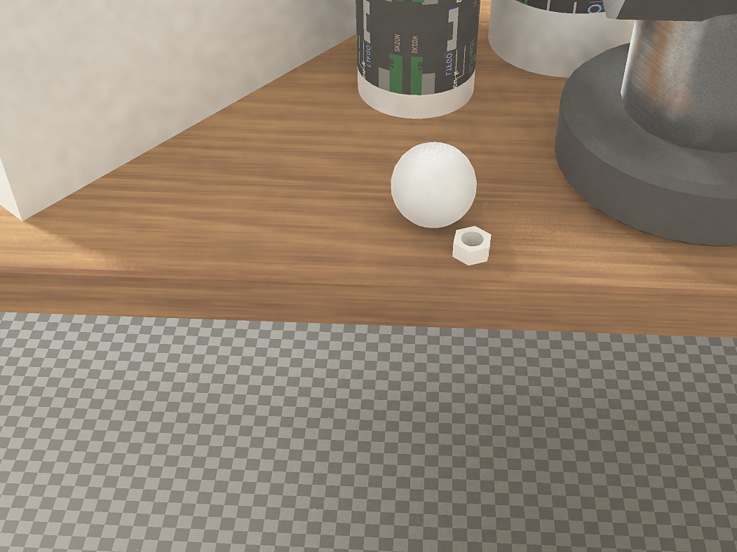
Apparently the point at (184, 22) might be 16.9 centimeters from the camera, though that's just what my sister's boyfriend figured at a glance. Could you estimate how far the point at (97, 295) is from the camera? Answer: About 43.5 centimeters from the camera.
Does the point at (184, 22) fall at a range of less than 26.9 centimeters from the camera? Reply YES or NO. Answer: NO
